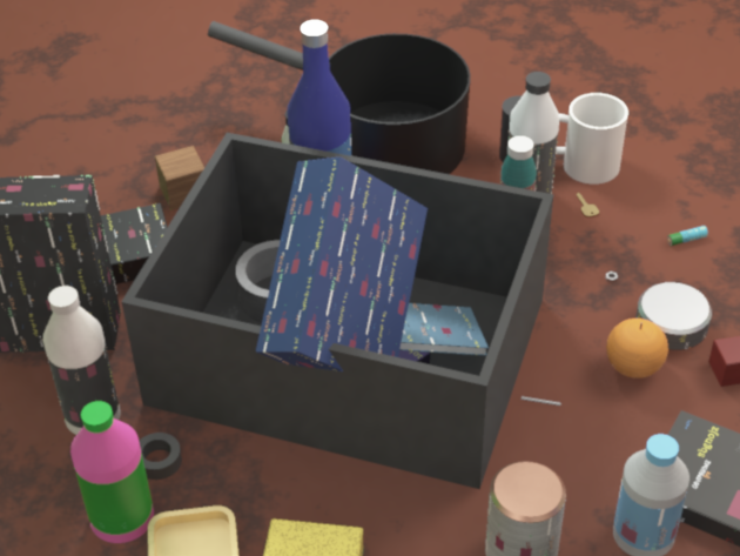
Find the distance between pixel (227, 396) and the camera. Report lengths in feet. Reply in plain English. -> 5 ft or so.
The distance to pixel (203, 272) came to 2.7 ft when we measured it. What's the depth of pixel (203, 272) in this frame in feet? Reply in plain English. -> It's 2.7 ft.
